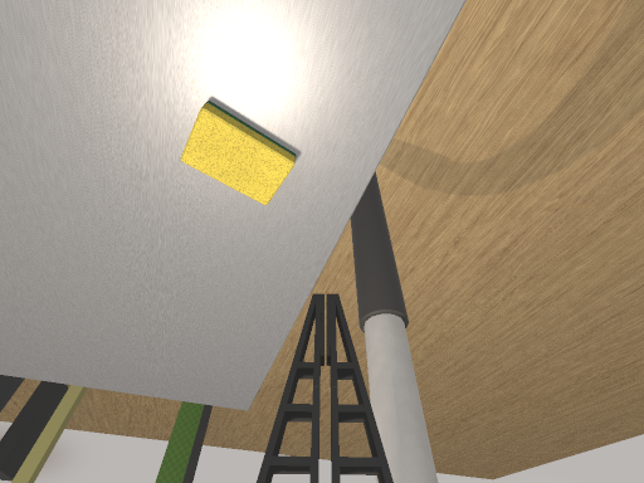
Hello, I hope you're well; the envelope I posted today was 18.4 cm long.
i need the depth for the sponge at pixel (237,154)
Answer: It's 34.1 cm away.
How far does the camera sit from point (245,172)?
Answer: Looks like 35.7 cm.
